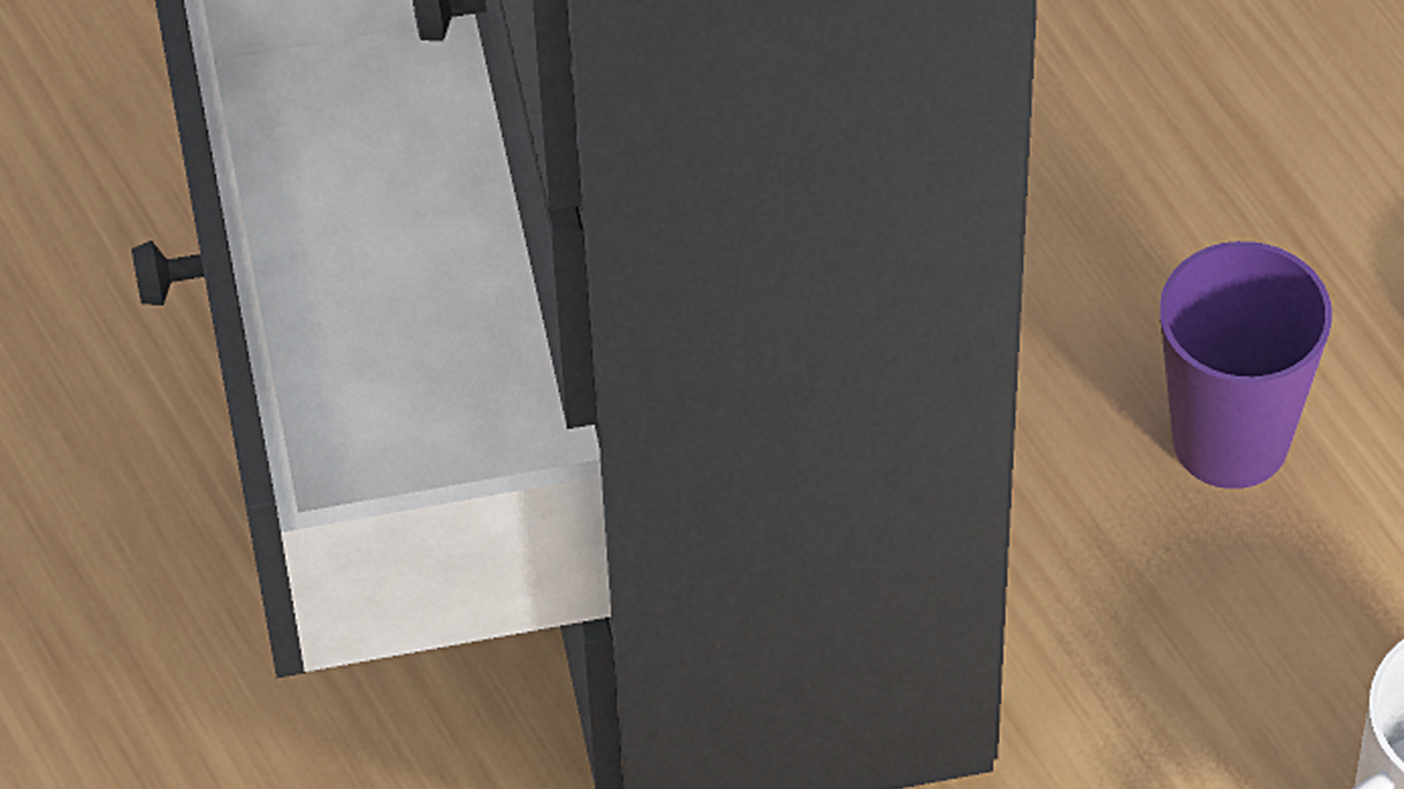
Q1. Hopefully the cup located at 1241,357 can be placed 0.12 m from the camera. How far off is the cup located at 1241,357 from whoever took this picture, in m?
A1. 2.37 m from the camera.

